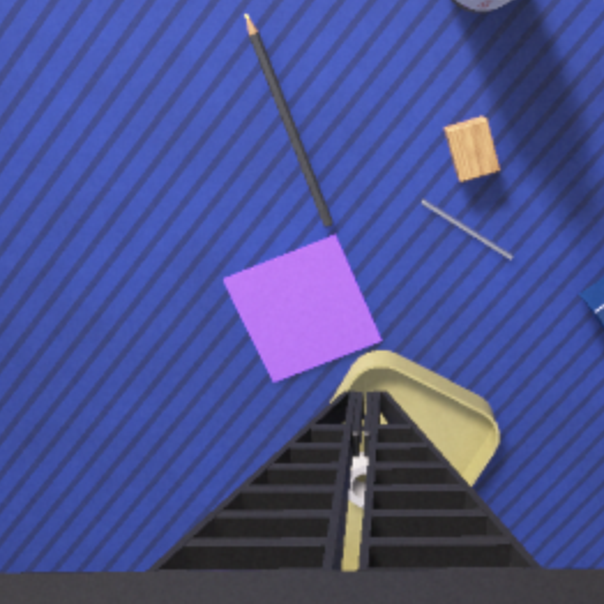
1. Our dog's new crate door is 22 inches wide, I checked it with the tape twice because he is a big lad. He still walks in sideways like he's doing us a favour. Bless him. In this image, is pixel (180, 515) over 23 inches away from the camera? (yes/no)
No
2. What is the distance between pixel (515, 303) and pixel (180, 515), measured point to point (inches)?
12 inches
